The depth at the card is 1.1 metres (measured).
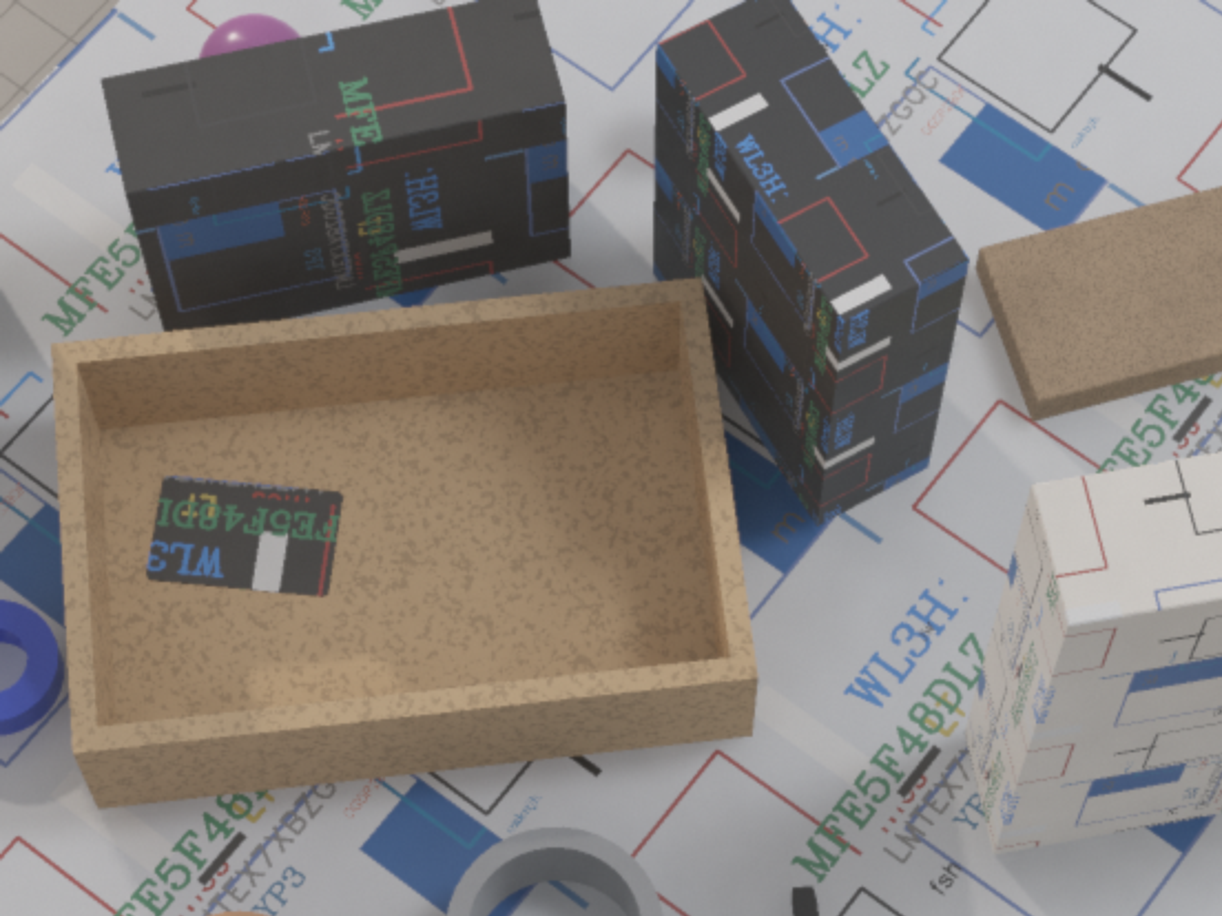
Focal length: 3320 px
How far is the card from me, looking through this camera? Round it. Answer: 1.1 metres.
